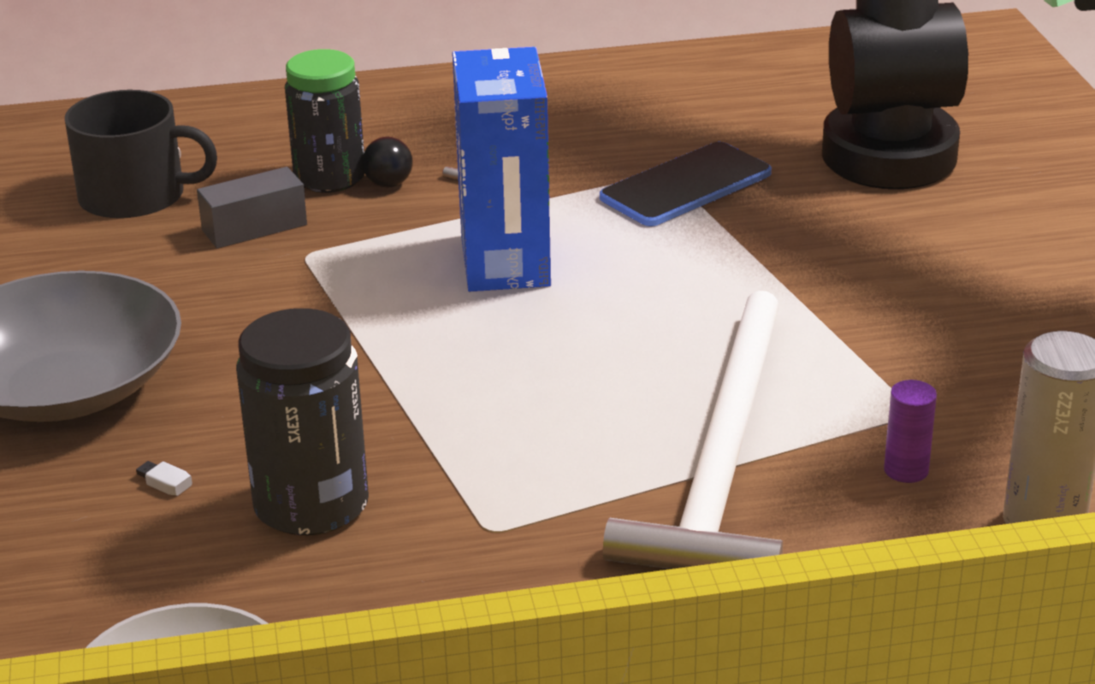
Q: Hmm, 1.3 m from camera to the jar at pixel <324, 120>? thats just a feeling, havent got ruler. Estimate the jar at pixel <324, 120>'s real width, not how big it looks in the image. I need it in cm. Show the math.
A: Distance ≈ 167.7 cm
Edge pixels: (288, 123), (361, 118)
Size in the image = √((361 - 288)² + (123 - 118)²) = 73 px
Focal length ≈ 2020 px
Actual size = distance · size in the image / focal length = 167.7 · 73 / 2020 = 6.1 cm
